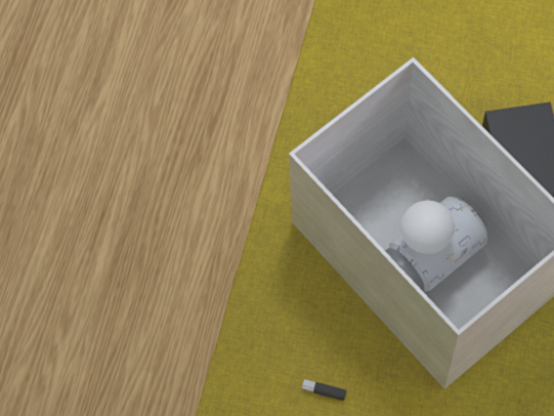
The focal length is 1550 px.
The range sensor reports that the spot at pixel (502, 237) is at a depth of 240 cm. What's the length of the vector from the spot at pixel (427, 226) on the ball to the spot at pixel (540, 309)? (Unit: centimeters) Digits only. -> 26
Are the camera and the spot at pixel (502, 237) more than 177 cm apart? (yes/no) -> Yes.
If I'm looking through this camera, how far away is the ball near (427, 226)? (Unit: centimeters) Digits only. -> 223
